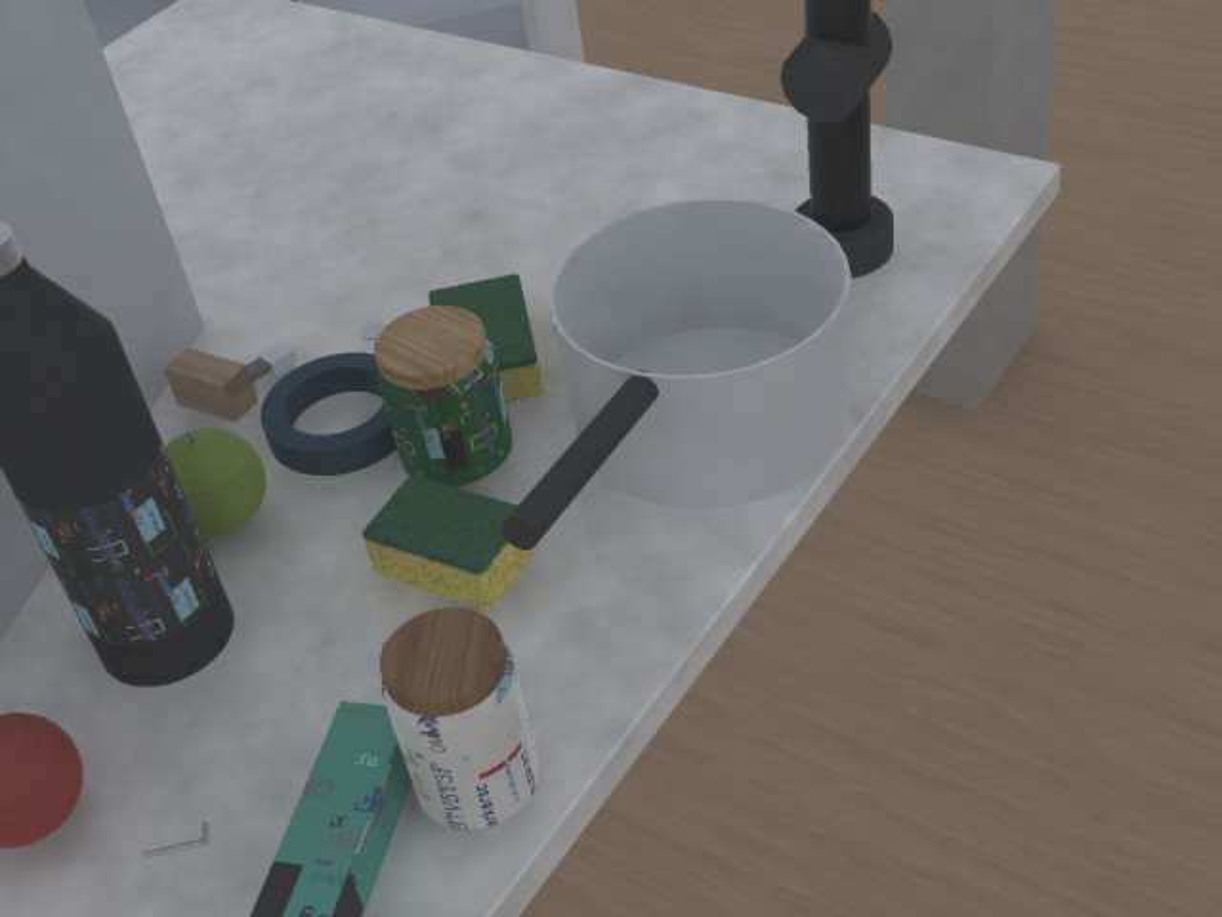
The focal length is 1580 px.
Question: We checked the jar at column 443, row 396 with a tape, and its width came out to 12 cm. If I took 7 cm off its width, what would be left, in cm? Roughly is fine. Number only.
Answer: 5

